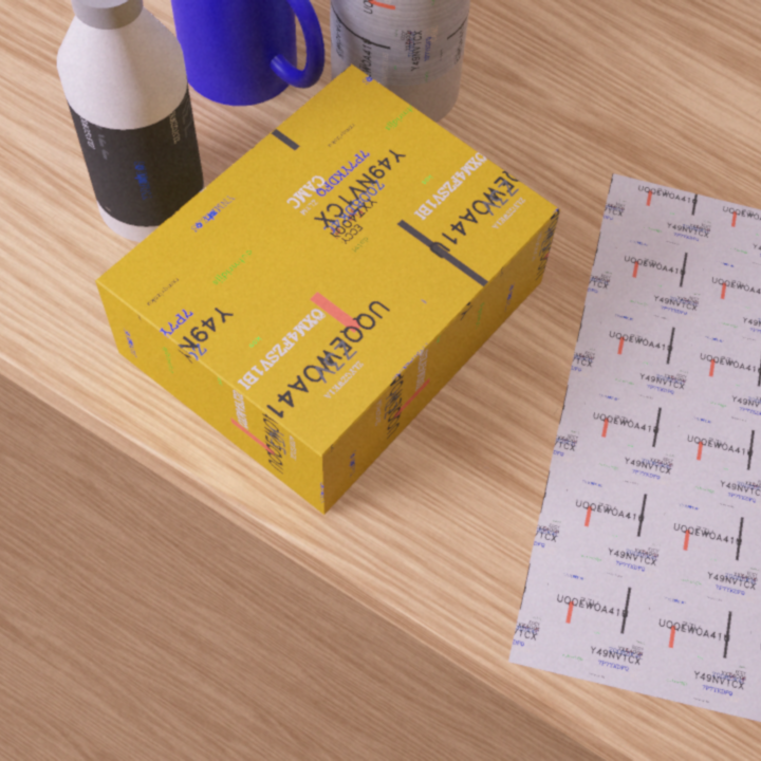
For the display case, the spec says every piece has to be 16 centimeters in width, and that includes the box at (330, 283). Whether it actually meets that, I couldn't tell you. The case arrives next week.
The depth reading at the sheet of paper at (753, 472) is 65 centimeters.
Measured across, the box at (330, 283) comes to 19 centimeters.
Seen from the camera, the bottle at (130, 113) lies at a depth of 57 centimeters.
